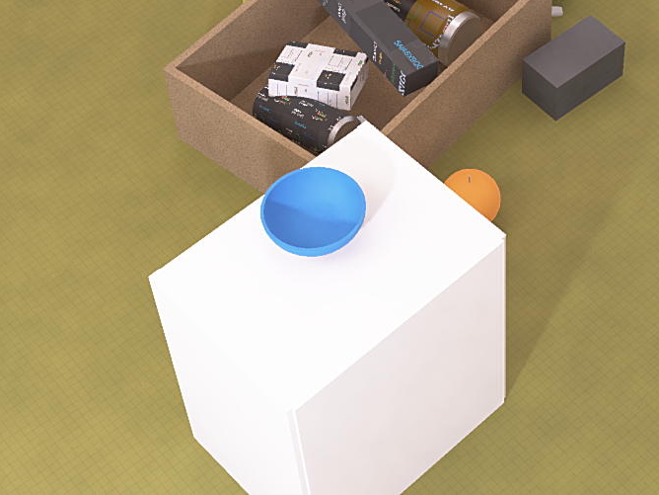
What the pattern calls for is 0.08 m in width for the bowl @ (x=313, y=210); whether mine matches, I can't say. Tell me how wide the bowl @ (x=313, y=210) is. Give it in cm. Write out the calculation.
Distance from the camera ~ 141.7 cm
Opposite edges: (260, 211), (365, 211)
Size in the image = 365 - 260 = 105 px
Focal length ~ 1590 px
Real size = distance from the camera * size in the image / focal length = 141.7 * 105 / 1590 = 9.4 cm
